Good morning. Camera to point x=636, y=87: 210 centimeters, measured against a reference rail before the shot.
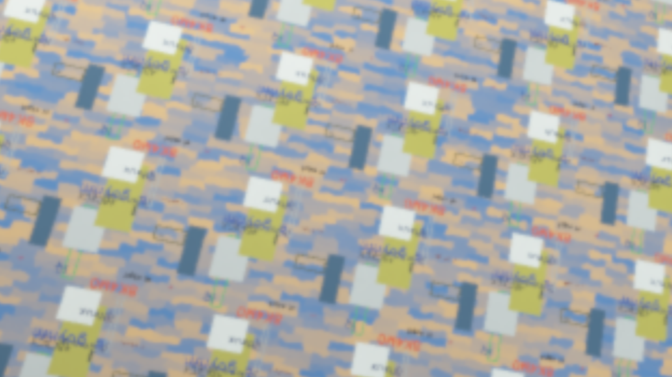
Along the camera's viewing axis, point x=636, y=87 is 210 centimeters out.
